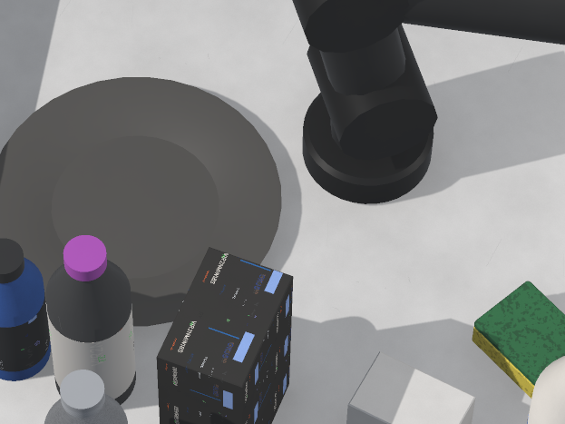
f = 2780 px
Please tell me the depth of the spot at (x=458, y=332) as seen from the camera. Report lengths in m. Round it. About 2.1m
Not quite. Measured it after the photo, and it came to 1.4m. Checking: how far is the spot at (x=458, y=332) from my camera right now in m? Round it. 1.4m
